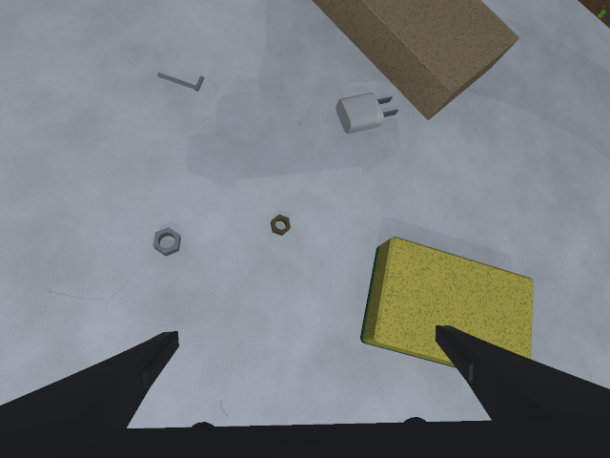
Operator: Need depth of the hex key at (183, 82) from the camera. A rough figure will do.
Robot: The distance from the camera to the hex key at (183, 82) is 31 cm.
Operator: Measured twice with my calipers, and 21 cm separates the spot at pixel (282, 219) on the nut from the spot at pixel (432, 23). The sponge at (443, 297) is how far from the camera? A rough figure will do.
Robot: The sponge at (443, 297) sits 27 cm from the camera.
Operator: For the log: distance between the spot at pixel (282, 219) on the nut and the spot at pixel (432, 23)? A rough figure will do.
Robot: The direct distance between the spot at pixel (282, 219) on the nut and the spot at pixel (432, 23) works out to 21 cm.
